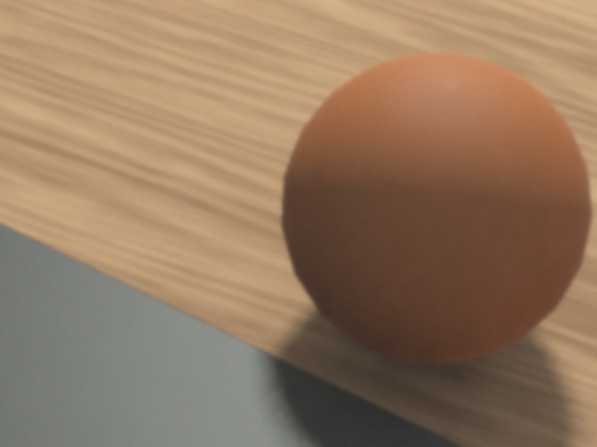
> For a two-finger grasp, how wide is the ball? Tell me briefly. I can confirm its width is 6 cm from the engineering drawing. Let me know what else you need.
6 cm
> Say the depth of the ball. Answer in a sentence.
The camera is 33.3 cm from the ball.
